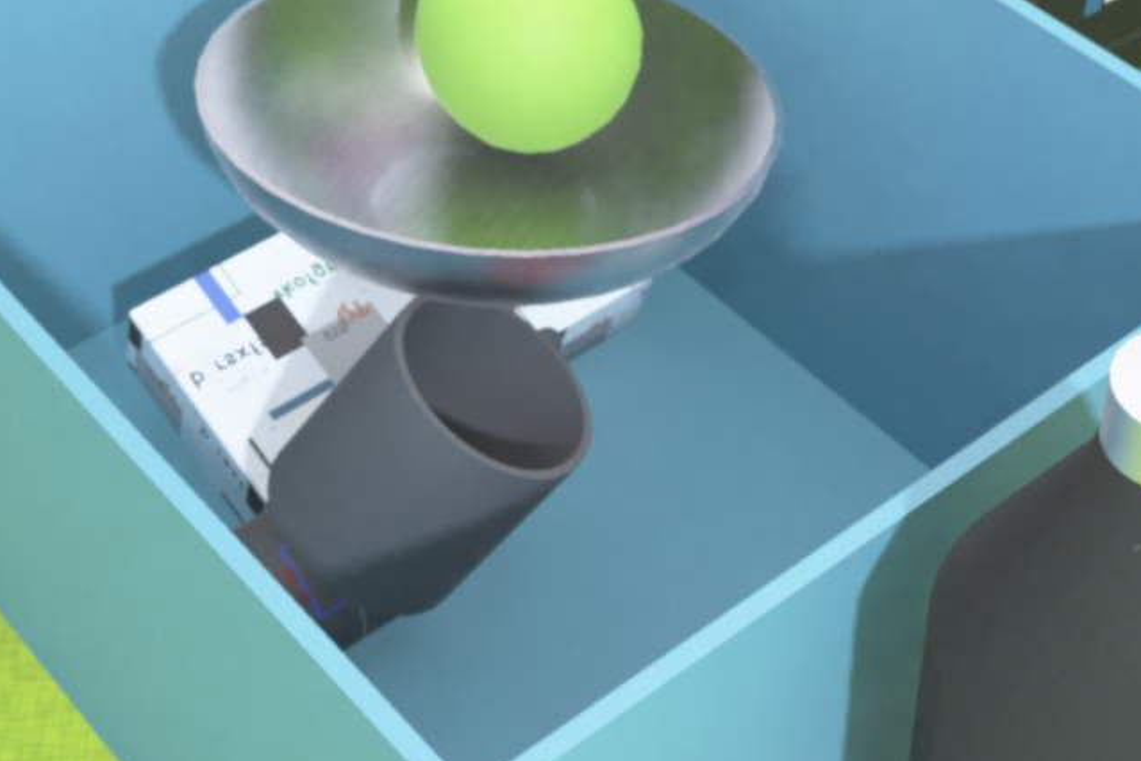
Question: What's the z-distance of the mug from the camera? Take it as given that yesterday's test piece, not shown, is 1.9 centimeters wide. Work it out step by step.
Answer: Real size ~ 7.0 cm
Edge pixels: (350, 369), (512, 531)
Size in the image = sqrt((512 - 350)**2 + (531 - 369)**2) = 229 px
Focal length ~ 2220 px
Distance = focal length * real size / size in the image = 2220 * 7.0 / 229 = 67.9 cm
